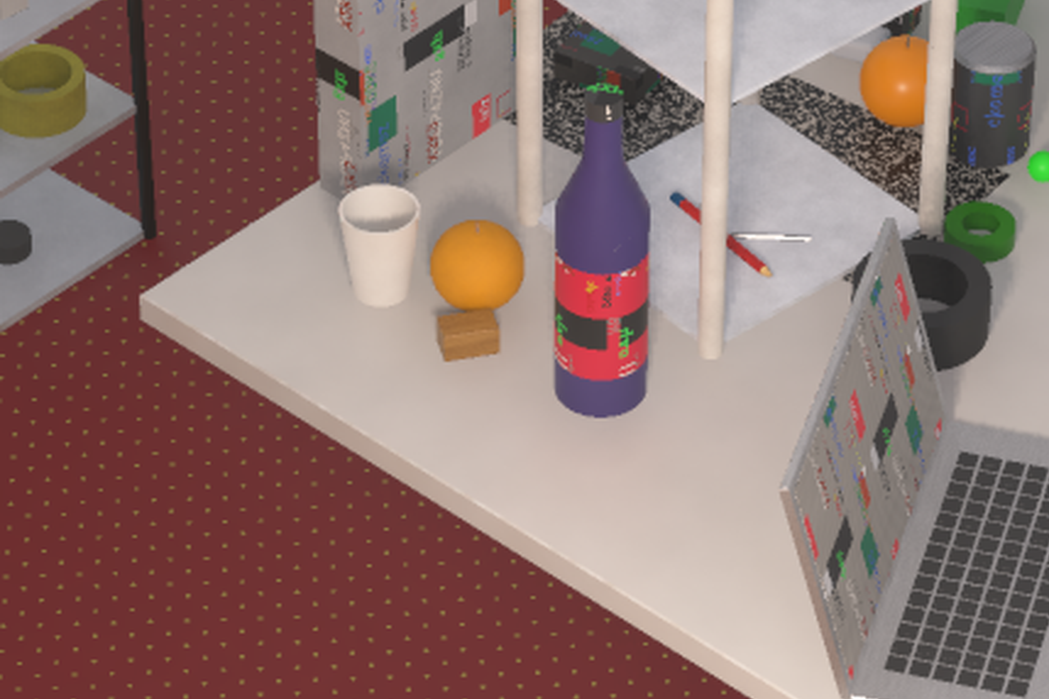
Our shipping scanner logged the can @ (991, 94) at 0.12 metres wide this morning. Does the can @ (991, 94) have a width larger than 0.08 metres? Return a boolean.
true
